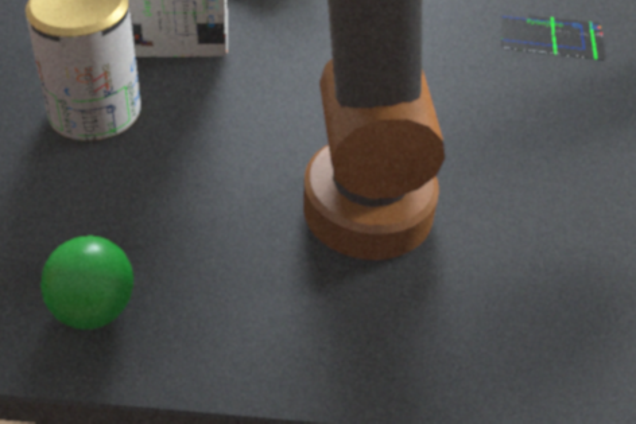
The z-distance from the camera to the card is 76.9 cm.
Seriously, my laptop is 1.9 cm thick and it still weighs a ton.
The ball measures 5.4 cm across.
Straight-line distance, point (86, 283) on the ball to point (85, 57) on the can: 17.5 cm.
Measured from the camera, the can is 62.1 cm away.
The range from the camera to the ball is 51.6 cm.
